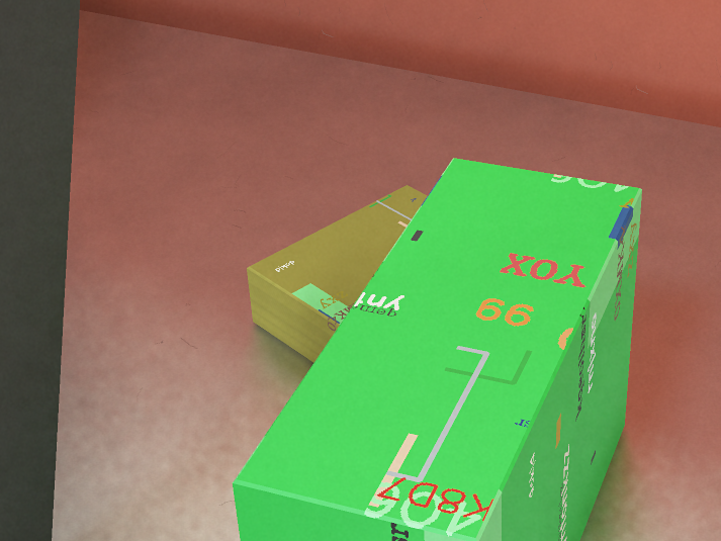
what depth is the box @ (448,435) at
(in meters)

0.367 m

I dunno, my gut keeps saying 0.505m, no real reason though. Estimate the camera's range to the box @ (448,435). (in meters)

0.367 m

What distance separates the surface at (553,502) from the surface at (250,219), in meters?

0.265 m

